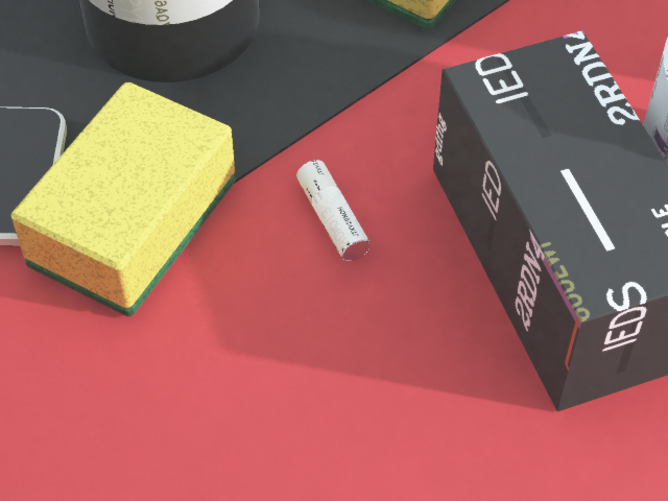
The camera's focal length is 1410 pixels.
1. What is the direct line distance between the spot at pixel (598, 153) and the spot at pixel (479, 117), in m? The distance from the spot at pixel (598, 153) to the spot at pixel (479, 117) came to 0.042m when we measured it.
0.042m
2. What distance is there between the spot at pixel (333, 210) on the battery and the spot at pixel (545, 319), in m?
approx. 0.094m
